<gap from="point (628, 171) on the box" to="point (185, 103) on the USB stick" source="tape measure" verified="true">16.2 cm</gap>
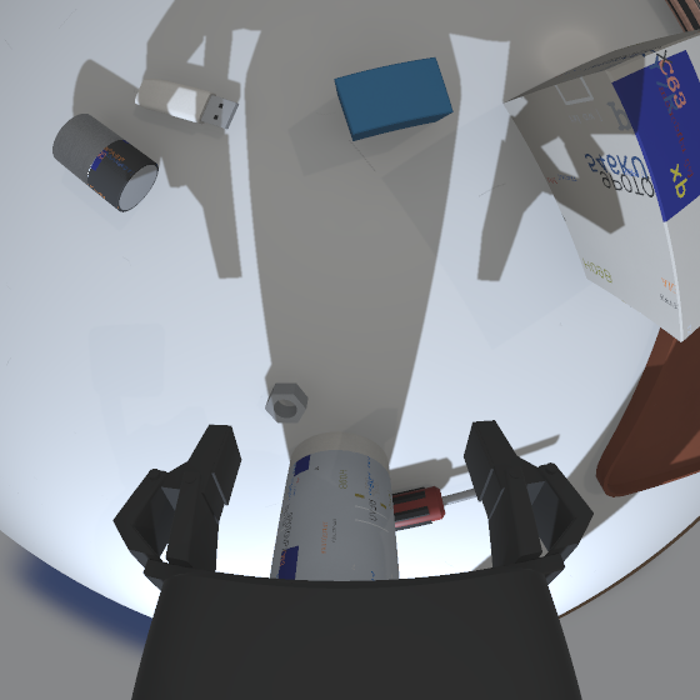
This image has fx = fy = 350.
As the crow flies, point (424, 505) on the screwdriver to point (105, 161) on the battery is 25.1 cm.
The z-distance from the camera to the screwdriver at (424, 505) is 20.4 cm.
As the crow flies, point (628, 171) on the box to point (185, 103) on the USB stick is 16.2 cm.
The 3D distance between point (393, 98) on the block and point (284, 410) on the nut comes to 15.7 cm.
